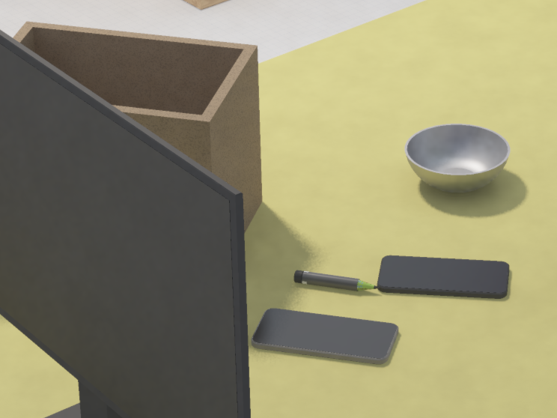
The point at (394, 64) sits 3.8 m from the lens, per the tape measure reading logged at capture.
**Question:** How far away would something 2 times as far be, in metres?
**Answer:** 7.6 meters

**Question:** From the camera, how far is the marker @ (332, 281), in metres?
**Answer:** about 3.2 meters

